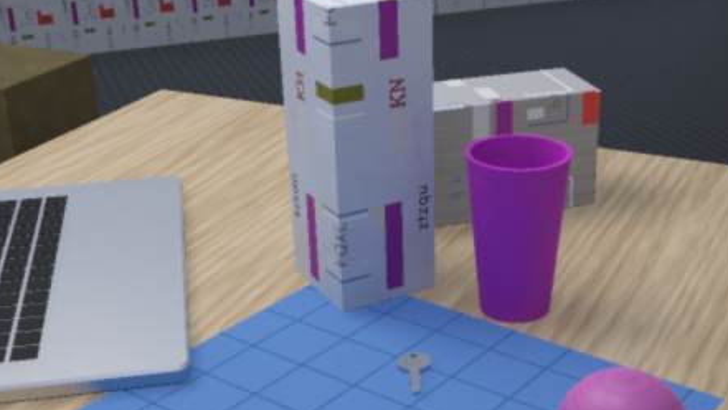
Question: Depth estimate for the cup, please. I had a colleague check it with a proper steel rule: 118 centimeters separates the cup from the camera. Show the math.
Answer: Depth: about 118.0 cm (your figure)
There's nothing to calculate: the depth is 118.0 cm.
